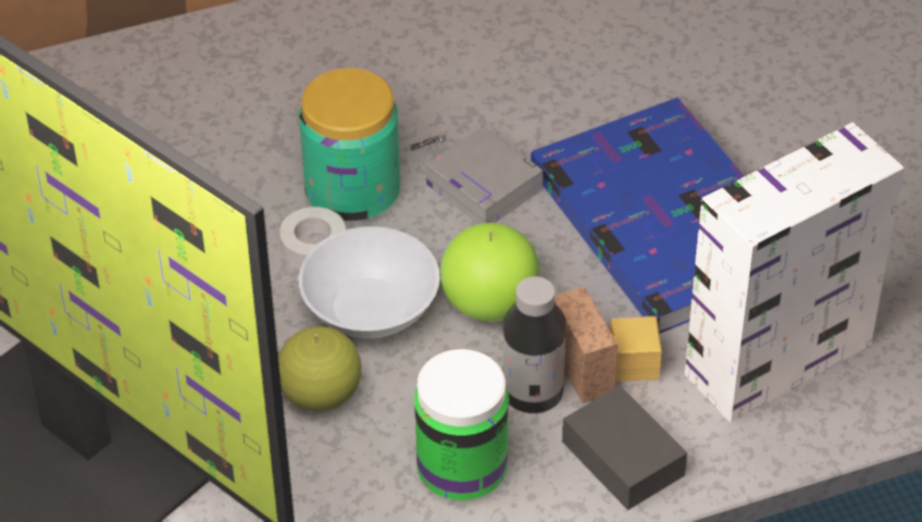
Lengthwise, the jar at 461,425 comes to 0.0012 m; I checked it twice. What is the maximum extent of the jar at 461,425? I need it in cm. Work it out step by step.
0.0012 m can't be right, so I'll go by the picture.
Depth ≈ 179.3 cm
Edge pixels: (461, 350), (461, 499)
Size in the image = 499 − 350 = 149 px
Focal length ≈ 2310 px
Real size = depth × size in the image ÷ focal length = 179.3 × 149 ÷ 2310 = 11.6 cm
